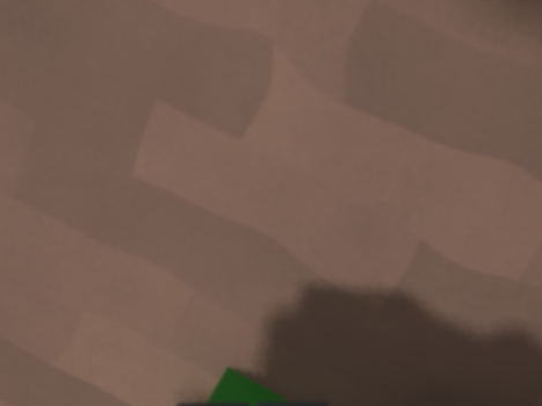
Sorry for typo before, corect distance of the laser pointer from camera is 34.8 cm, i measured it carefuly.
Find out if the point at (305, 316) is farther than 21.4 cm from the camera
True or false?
False.
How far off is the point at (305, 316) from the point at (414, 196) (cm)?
3 cm.
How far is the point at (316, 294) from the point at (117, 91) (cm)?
5.1 cm.
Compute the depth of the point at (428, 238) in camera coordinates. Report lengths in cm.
13.9 cm.
